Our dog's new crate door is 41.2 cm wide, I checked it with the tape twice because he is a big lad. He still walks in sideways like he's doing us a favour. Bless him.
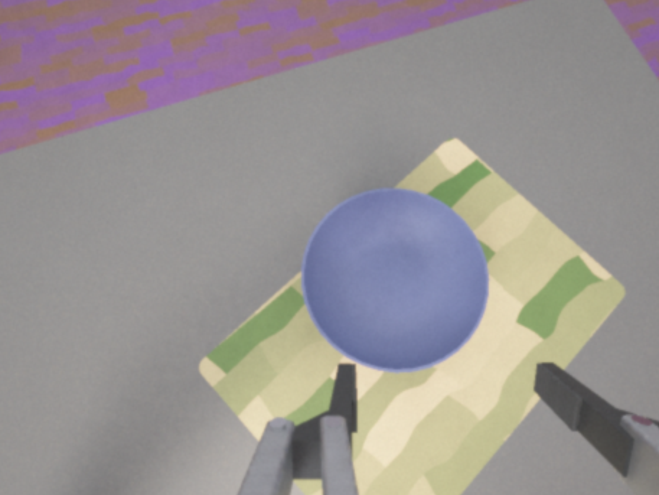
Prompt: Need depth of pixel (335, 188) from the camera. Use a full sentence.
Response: The camera sees pixel (335, 188) at a depth of 40.7 cm.

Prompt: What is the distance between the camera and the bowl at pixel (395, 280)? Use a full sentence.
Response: The distance from the camera to the bowl at pixel (395, 280) is 36.7 cm.

